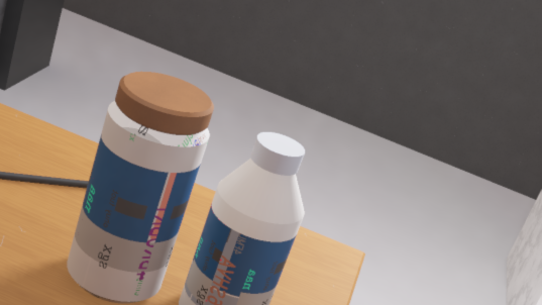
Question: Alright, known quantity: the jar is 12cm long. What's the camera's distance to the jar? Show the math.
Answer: Physical size = 12.0 cm, as given
Edge pixels: (107, 300), (171, 76)
Size in pixels = √((171 − 107)² + (300 − 76)²) = 233 px
Focal length ≈ 940 px
Depth = focal length × physical size / size in pixels = 940 × 12.0 / 233 = 48.4 cm
